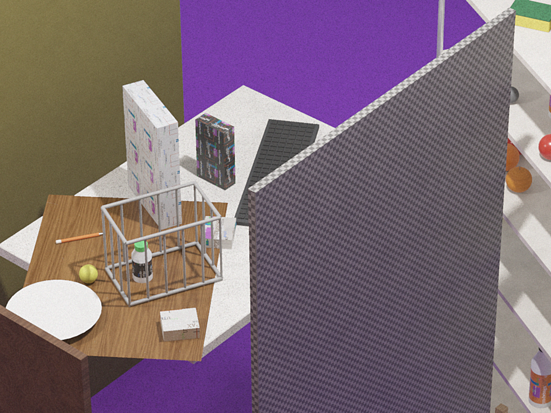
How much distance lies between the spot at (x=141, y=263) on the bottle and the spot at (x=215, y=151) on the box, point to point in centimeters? ~41 centimeters
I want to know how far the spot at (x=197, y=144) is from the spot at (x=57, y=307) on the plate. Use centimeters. ~60 centimeters
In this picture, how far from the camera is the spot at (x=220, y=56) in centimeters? ~771 centimeters
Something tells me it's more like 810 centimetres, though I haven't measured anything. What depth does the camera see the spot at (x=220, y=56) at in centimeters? ~771 centimeters
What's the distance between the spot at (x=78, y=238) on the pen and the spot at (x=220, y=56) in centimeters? ~242 centimeters
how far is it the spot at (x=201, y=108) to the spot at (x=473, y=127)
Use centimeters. ~235 centimeters
